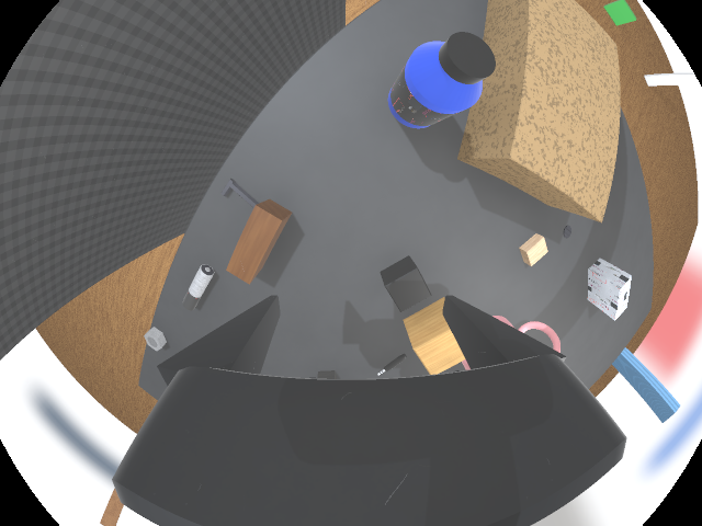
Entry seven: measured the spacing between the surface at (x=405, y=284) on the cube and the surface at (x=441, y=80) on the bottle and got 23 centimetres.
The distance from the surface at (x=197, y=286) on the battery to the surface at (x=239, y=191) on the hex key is 16 centimetres.
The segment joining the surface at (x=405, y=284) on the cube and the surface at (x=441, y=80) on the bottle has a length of 23 centimetres.
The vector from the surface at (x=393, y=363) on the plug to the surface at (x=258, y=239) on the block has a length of 30 centimetres.
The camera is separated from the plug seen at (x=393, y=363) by 40 centimetres.
